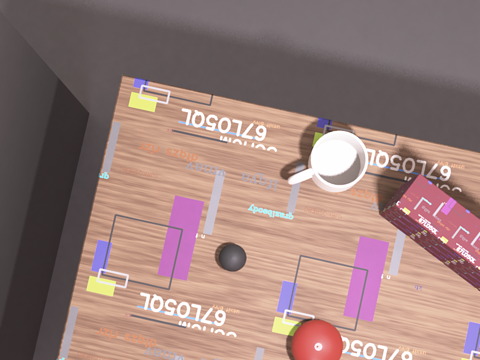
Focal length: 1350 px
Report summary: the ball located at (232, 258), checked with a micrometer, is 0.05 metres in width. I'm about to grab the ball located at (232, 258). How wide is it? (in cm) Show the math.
Real size = 5.0 cm, as given
So the width is 5.0 cm.
